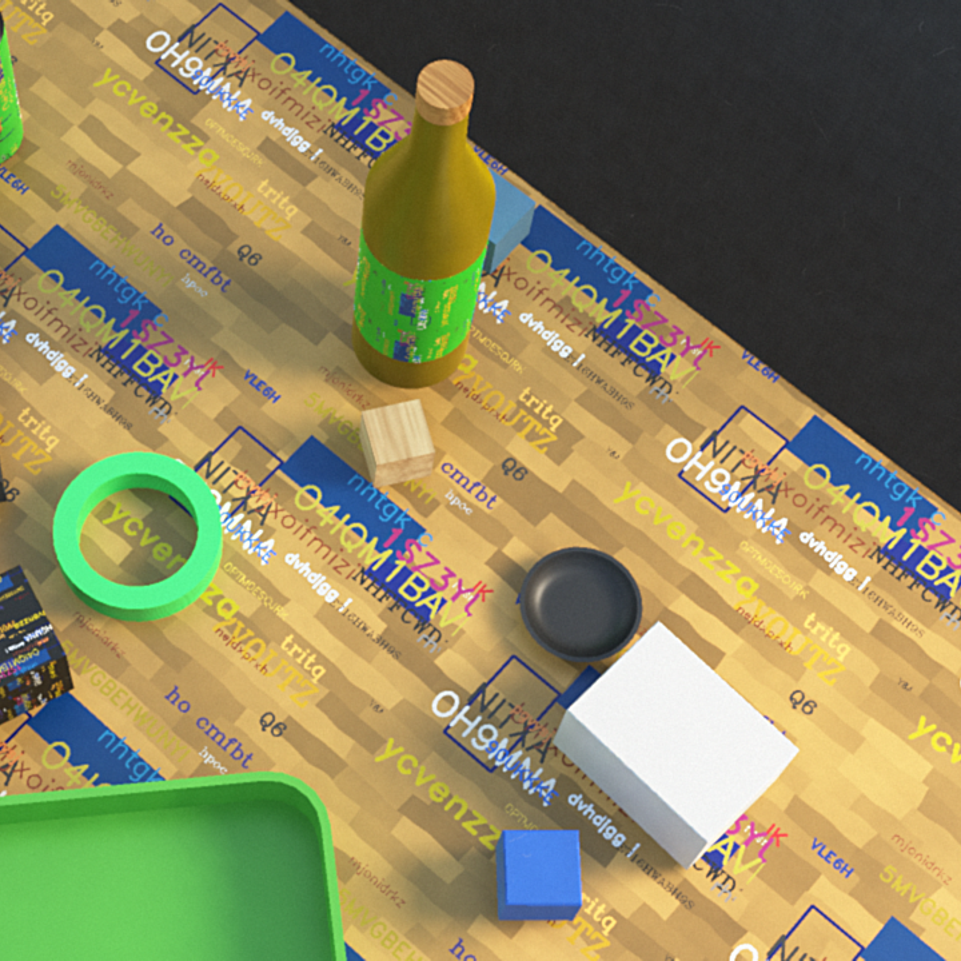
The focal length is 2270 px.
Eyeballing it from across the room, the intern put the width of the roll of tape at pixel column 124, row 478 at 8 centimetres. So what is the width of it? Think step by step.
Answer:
Depth ≈ 140.3 cm
Opposite edges: (54, 537), (222, 537)
Apparent size = 222 − 54 = 168 px
True size = depth × apparent size / focal length = 140.3 × 168 / 2270 = 10.4 cm
